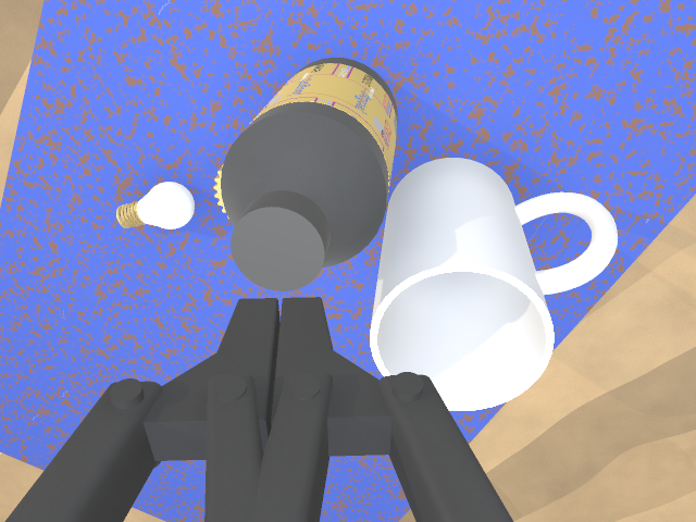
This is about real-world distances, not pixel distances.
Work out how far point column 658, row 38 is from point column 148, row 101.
About 25.5 centimetres.
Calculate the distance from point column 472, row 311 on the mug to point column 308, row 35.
Straight line: 16 centimetres.
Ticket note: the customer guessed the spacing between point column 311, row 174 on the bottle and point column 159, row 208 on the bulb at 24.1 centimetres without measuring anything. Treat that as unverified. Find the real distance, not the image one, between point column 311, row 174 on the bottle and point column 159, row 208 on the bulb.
Looks like 15.1 centimetres.
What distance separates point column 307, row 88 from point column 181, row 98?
10.6 centimetres
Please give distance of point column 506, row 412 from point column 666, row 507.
Looks like 14.3 centimetres.
